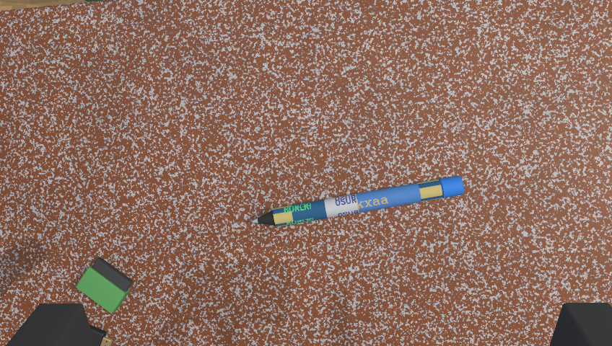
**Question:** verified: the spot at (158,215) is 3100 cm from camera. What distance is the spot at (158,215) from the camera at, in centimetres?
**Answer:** That 3100 cm doesn't fit this picture. I'd estimate 34.8 cm.

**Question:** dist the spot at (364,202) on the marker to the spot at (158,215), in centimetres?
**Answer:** 15.2 cm

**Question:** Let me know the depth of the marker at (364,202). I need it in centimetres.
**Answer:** 32.1 cm

